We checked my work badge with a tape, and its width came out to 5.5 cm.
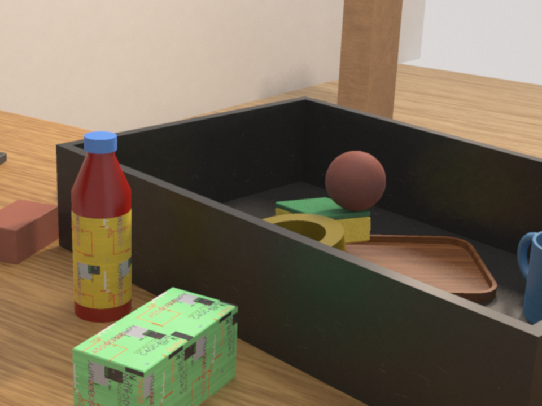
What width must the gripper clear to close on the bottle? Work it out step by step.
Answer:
Depth: about 92.8 cm
Opposite edges: (72, 227), (131, 226)
Apparent span = sqrt((131 - 72)^2 + (227 - 226)^2) = 59 px
Focal length: about 990 px
True span = depth * apparent span / focal length = 92.8 * 59 / 990 = 5.5 cm
